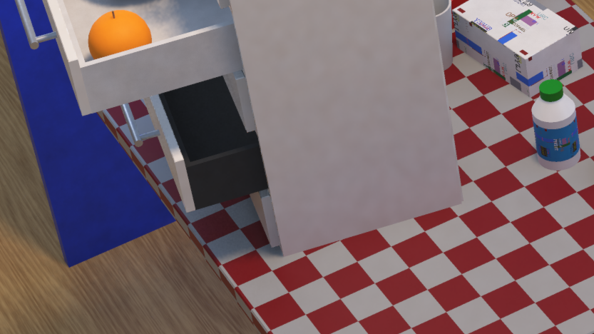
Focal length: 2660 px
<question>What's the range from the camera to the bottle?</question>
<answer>342 centimetres.</answer>
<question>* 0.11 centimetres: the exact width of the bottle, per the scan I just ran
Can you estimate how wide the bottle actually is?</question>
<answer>It looks closer to 5 centimetres, so I'd double-check that 0.11 centimetres.</answer>
